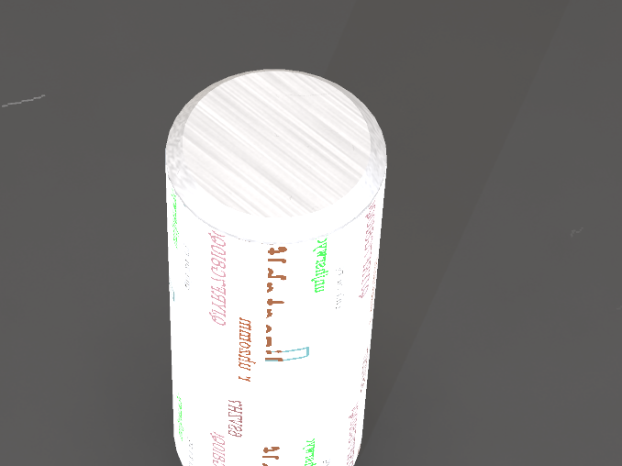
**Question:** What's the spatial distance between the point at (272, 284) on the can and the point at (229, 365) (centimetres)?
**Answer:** Roughly 4 cm.

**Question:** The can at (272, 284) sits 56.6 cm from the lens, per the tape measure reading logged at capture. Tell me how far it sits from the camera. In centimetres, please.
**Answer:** The depth is 56.6 cm.

